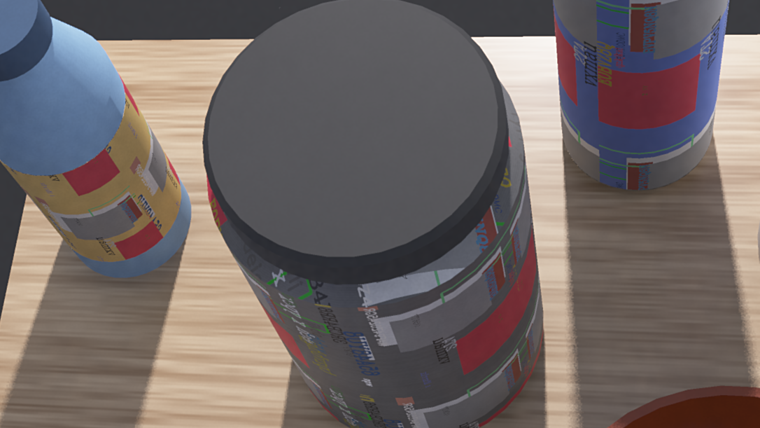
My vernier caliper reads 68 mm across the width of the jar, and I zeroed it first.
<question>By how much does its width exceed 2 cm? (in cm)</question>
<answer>That comes to 4.8 cm.</answer>
